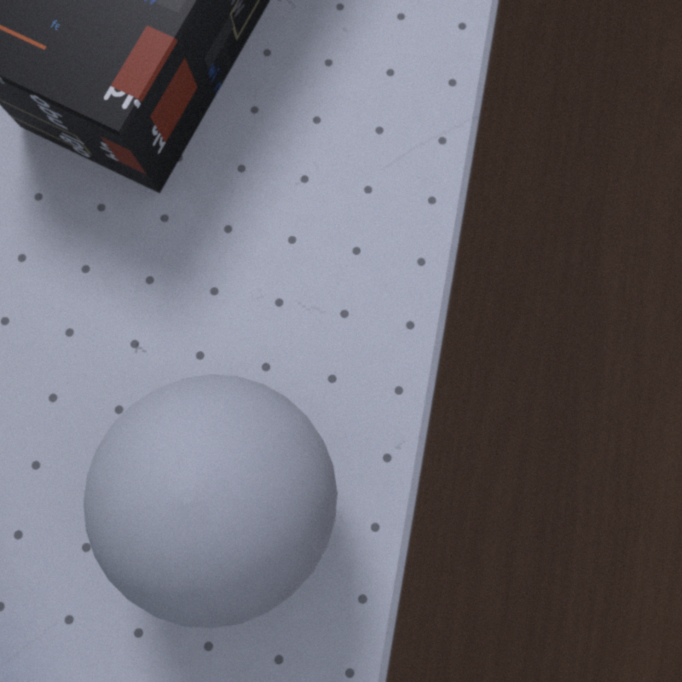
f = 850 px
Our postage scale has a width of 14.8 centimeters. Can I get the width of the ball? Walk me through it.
Depth: about 18.2 cm
Edge pixels: (121, 415), (299, 586)
Size in the image = sqrt((299 - 121)^2 + (586 - 415)^2) = 247 px
Physical size = depth * size in the image / focal length = 18.2 * 247 / 850 = 5.3 cm
